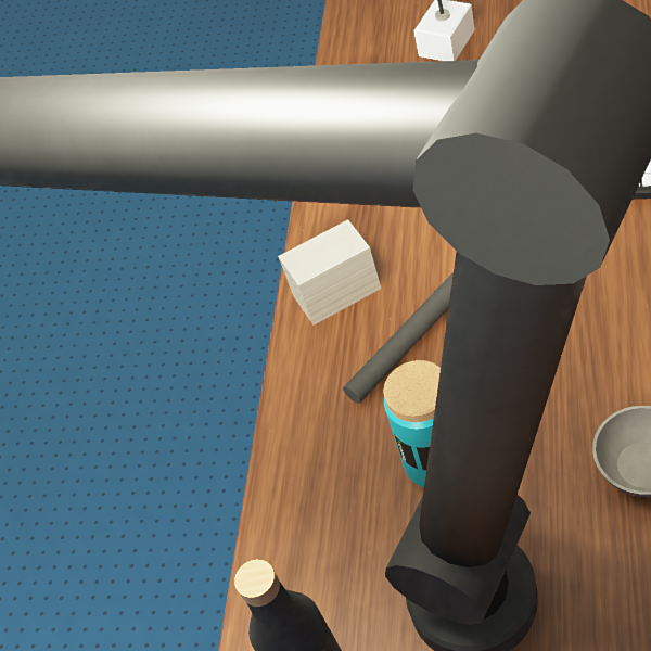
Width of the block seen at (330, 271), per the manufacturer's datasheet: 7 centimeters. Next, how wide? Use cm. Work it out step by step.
True span = 7.0 cm (as stated)
So the width is 7.0 cm.
